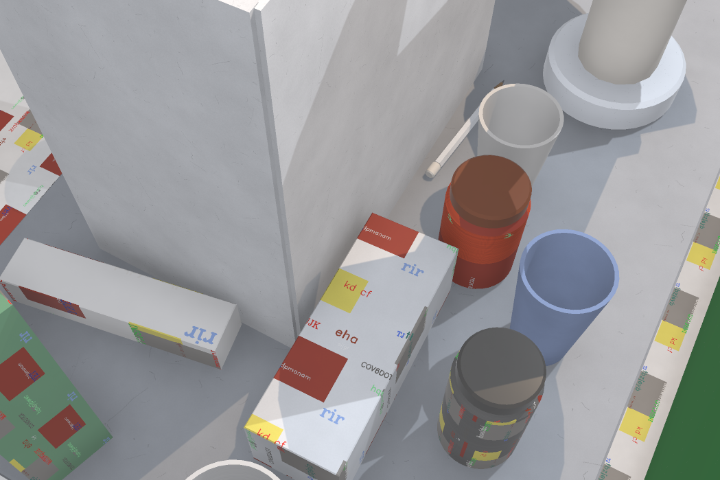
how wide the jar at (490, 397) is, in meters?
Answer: 0.056 m or so.
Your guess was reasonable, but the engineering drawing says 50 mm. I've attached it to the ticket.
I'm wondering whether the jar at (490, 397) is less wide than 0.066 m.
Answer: Yes.
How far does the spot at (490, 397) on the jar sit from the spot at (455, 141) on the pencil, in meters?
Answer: 0.279 m
